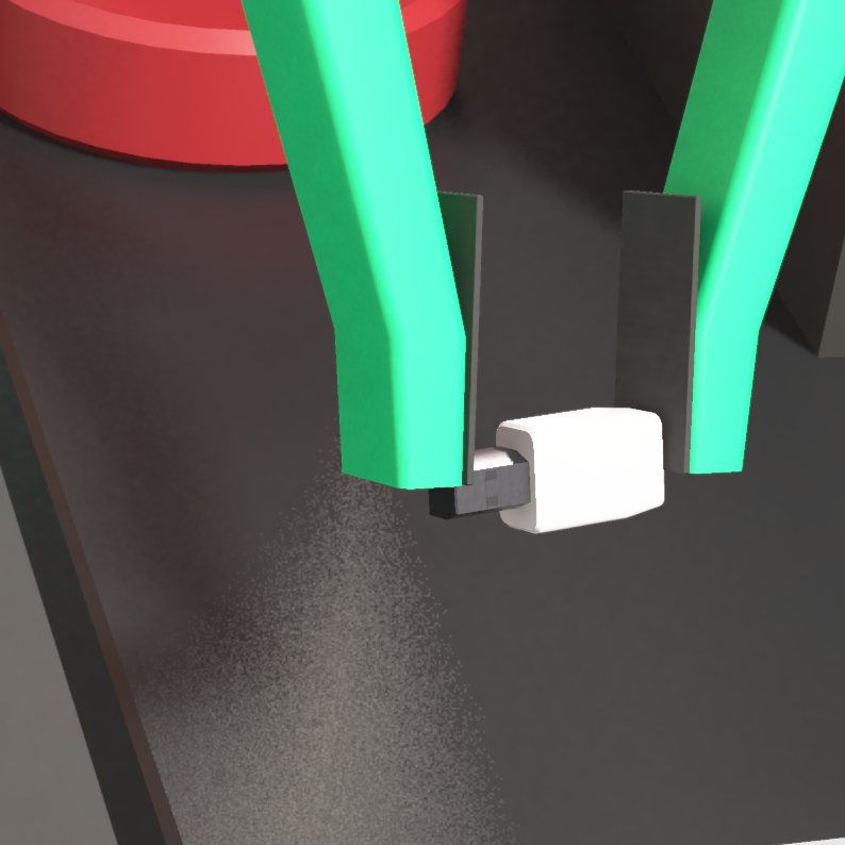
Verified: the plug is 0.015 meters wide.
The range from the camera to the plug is 0.366 meters.
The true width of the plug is 0.015 meters.
